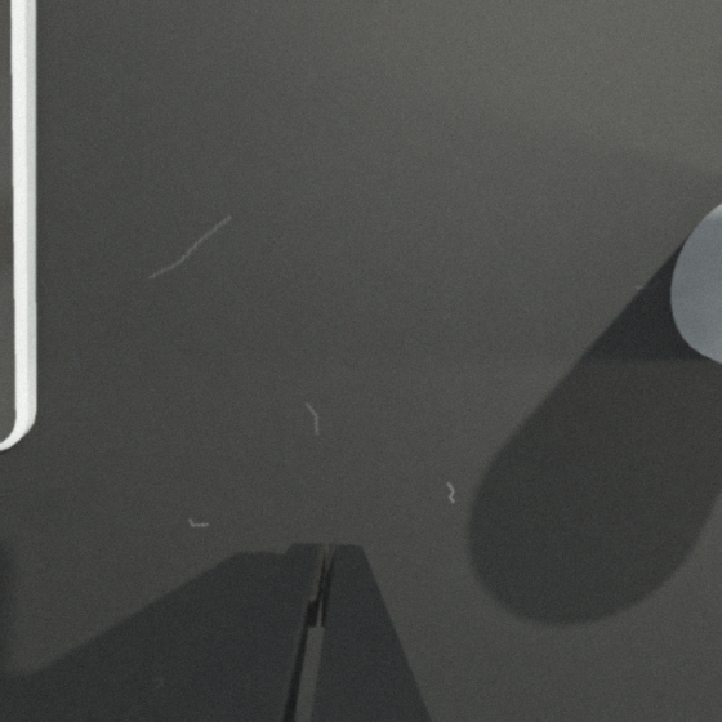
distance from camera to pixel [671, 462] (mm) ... 182
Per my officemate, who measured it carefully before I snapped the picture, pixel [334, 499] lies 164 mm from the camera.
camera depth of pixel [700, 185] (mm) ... 156
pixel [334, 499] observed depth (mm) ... 164
